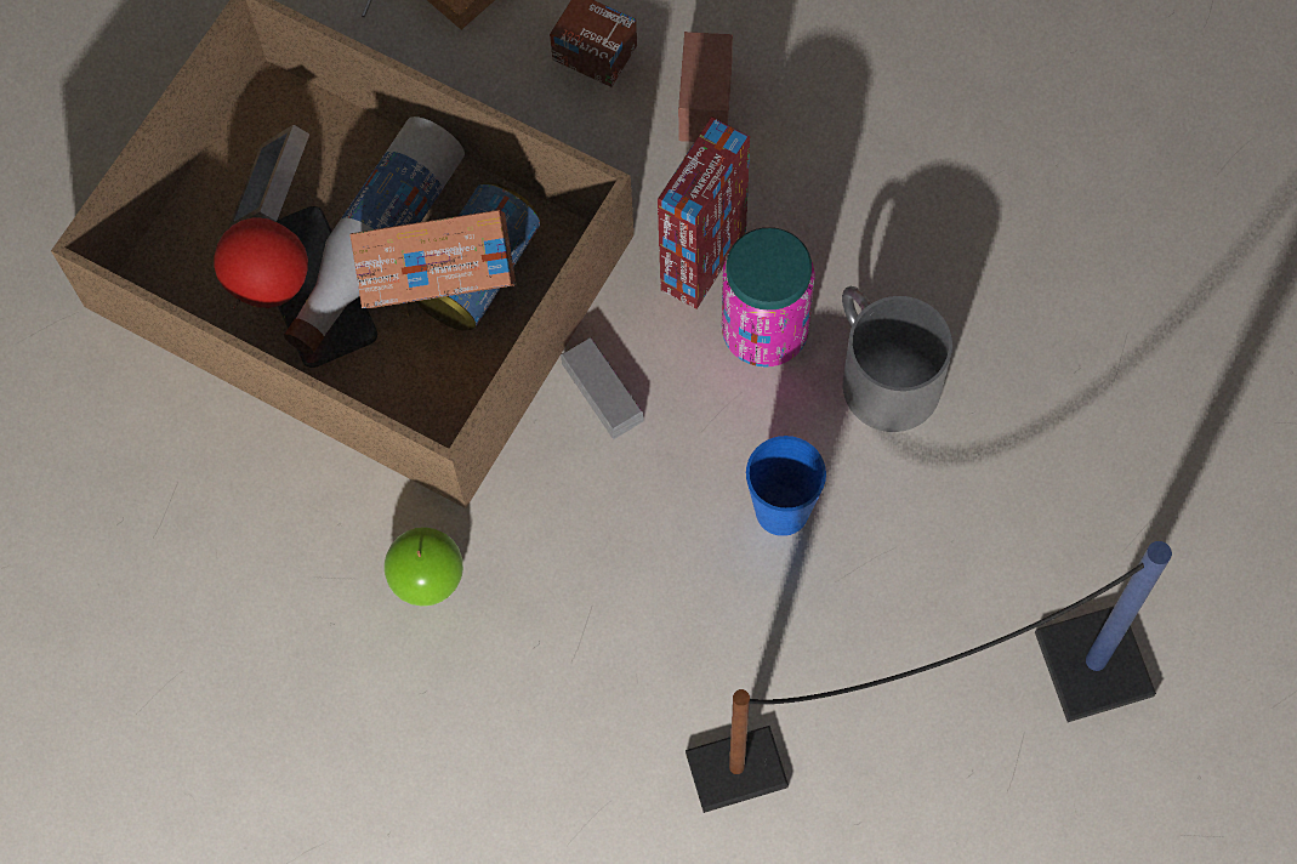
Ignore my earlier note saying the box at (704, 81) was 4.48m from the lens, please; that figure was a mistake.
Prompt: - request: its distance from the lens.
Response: 2.15m

